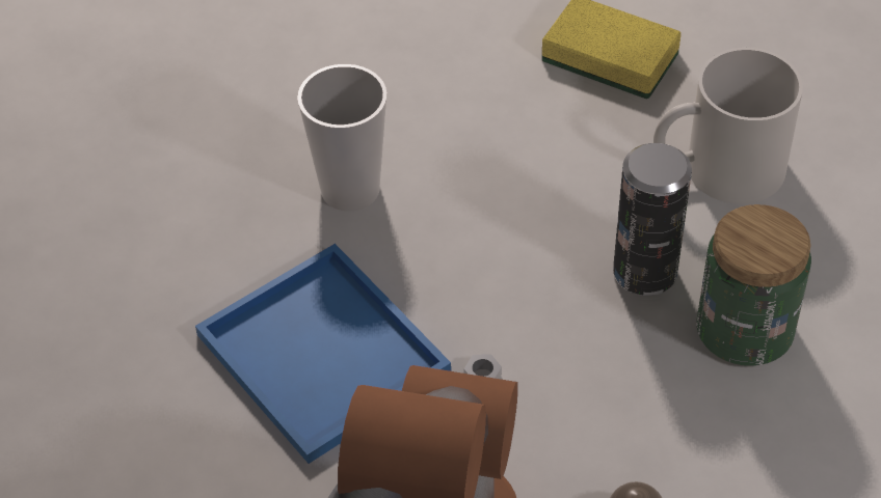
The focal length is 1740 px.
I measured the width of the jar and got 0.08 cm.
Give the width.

Roughly 0.08 m. The 0.08 cm figure must have the wrong number or unit.

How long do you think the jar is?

0.13 m

